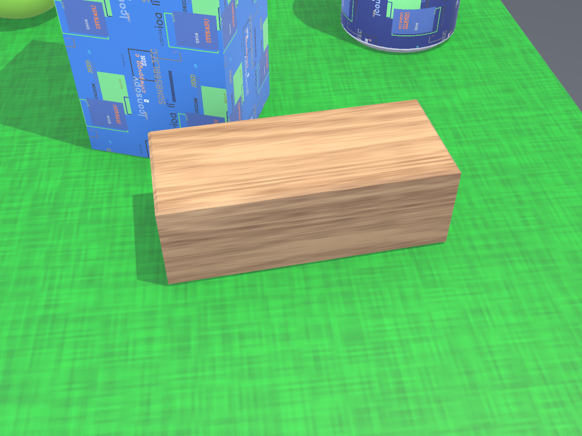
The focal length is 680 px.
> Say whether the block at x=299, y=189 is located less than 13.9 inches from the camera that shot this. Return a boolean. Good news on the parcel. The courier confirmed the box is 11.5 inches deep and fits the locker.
true
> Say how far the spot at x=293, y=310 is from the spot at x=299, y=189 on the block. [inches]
2
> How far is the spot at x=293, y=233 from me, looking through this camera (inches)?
10.9
